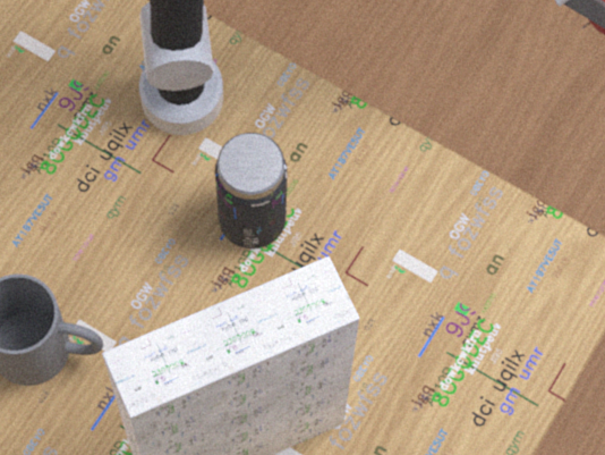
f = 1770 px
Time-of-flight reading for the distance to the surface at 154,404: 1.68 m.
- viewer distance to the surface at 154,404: 1.68 m
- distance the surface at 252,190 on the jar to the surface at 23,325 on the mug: 0.34 m
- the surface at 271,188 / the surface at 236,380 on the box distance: 0.34 m
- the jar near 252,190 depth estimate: 2 m
